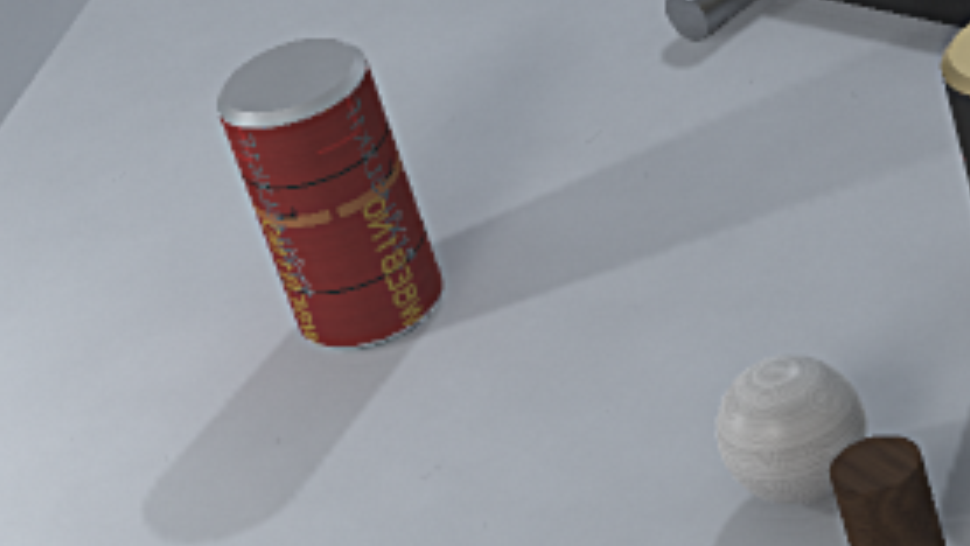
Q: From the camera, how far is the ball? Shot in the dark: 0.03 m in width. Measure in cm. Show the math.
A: Physical span ≈ 4.7 cm
Edge pixels: (728, 389), (835, 456)
Apparent span = √((835 - 728)² + (456 - 389)²) = 126 px
Focal length ≈ 3660 px
Distance from the camera = focal length · physical span / apparent span = 3660 · 4.7 / 126 = 136.5 cm
